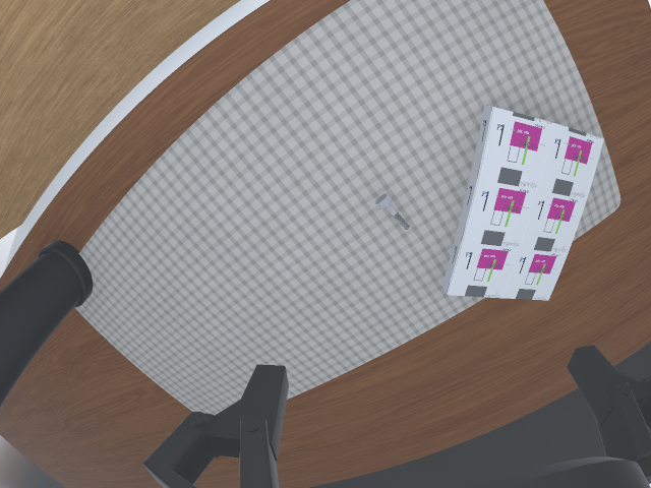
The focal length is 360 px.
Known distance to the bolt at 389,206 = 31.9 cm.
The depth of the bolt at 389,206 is 31.9 cm.
